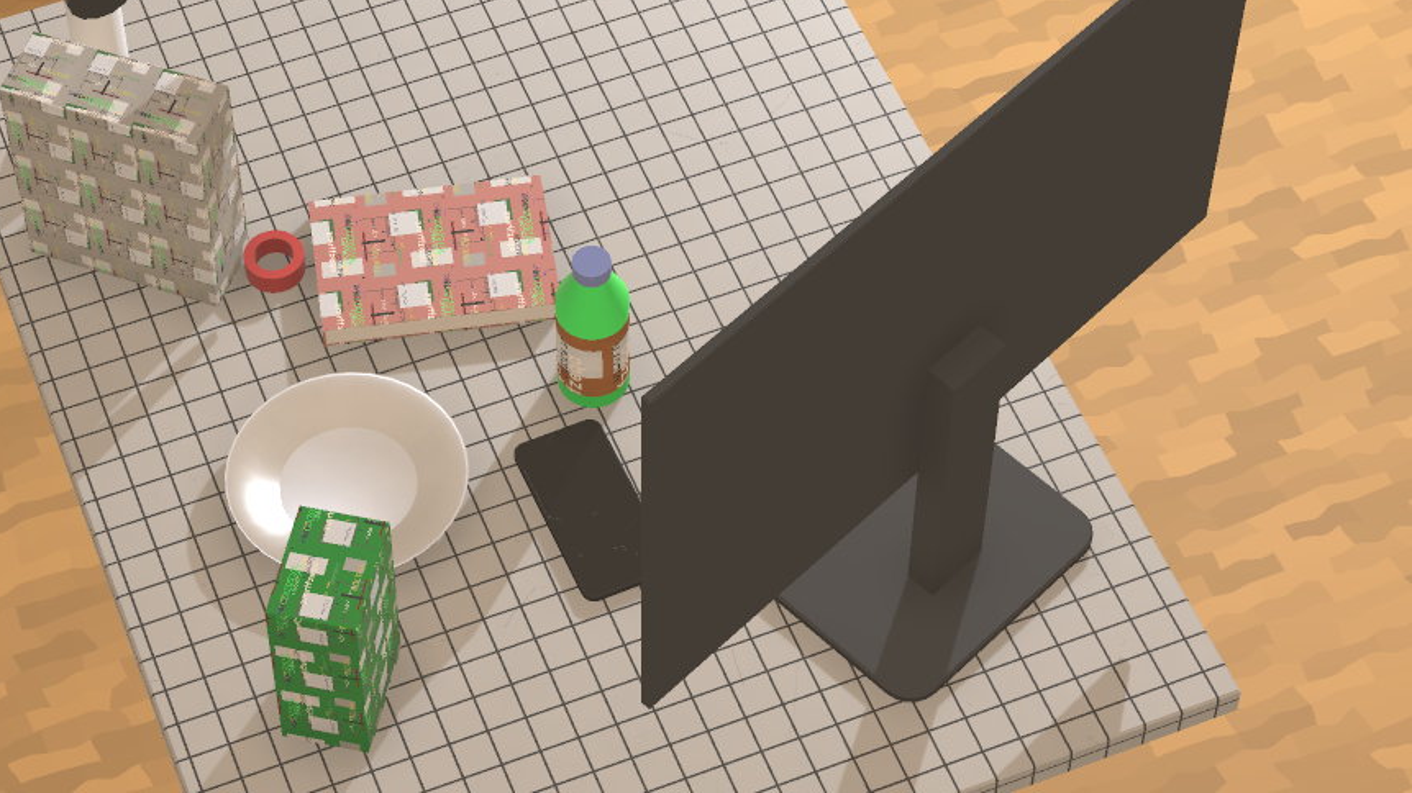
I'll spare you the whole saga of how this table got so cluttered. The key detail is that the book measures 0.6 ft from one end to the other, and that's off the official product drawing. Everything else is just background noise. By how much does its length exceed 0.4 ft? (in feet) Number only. 0.2
